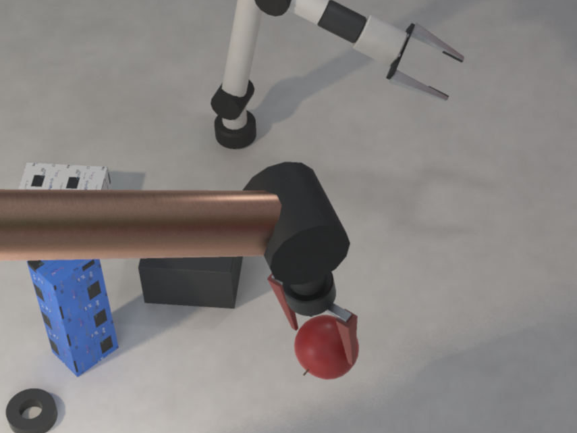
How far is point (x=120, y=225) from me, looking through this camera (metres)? around 1.35 m
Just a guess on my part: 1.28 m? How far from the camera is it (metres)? around 1.35 m
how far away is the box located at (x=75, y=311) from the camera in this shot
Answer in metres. around 1.81 m
